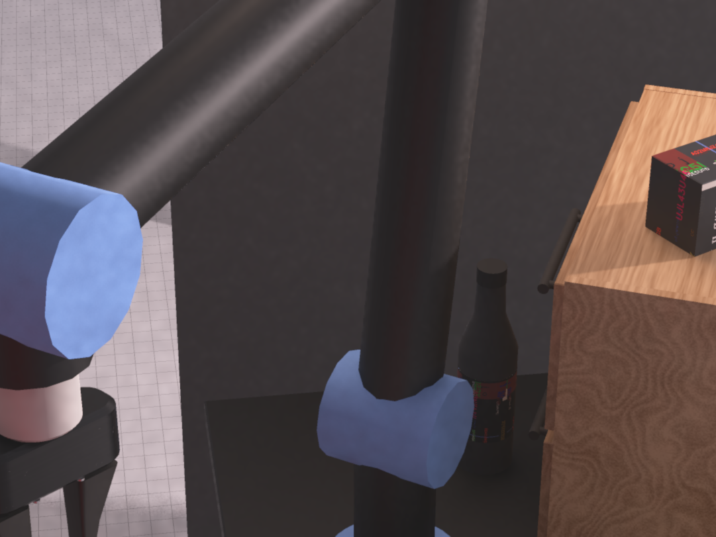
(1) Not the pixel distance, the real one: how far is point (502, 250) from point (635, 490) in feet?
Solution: 2.5
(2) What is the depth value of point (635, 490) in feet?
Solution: 5.6
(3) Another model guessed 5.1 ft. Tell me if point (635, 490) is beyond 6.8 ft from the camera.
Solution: No.
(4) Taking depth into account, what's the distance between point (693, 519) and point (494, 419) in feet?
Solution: 0.9
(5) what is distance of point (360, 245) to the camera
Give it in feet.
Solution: 7.8
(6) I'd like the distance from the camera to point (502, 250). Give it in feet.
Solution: 7.9
